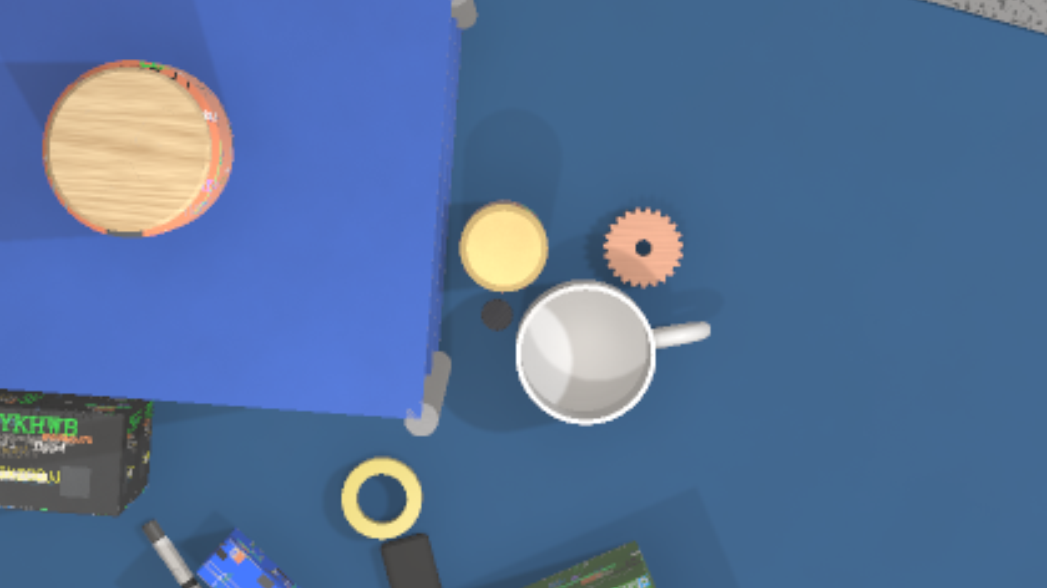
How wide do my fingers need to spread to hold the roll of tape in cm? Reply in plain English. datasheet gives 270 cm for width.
Roughly 5 cm. The 270 cm figure must have the wrong number or unit.
